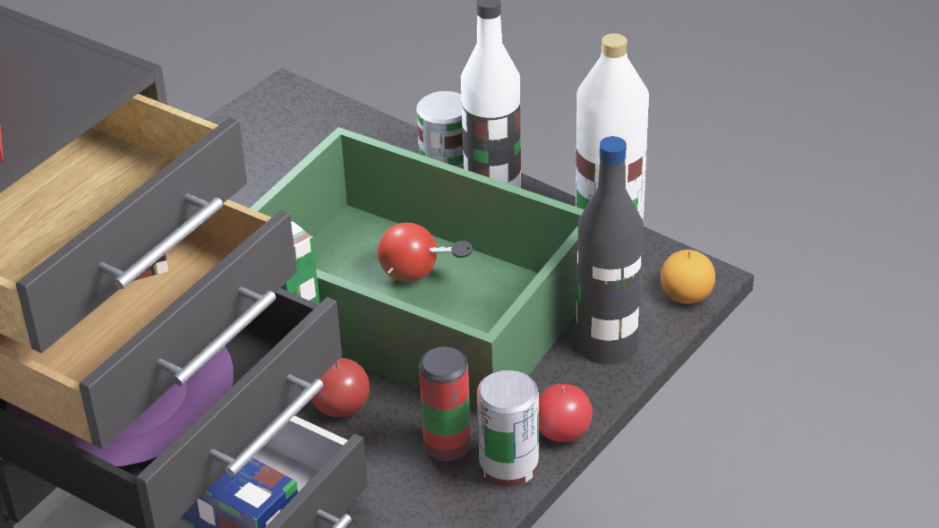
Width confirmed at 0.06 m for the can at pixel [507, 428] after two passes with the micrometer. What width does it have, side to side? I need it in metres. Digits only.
0.06
